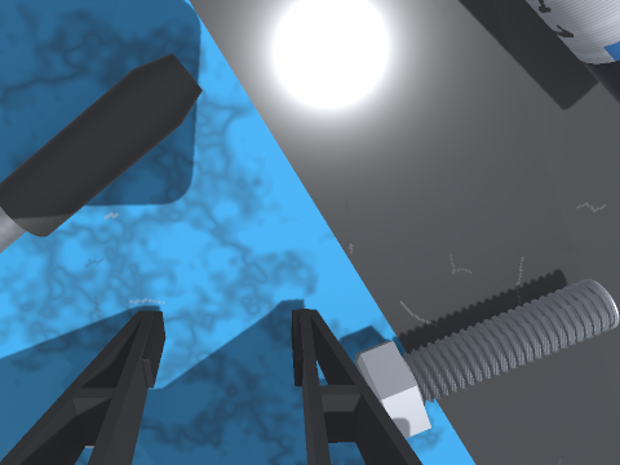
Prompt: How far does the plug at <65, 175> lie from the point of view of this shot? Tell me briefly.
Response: 8.9 centimeters from the camera.

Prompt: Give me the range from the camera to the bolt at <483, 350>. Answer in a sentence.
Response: The camera is 11.3 centimeters from the bolt at <483, 350>.

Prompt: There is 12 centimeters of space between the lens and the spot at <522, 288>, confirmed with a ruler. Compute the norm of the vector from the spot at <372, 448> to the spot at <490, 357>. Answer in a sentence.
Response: I get 3.7 centimeters.

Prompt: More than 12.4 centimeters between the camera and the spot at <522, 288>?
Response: no

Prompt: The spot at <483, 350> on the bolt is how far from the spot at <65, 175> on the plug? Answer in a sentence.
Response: I get 8.4 centimeters.

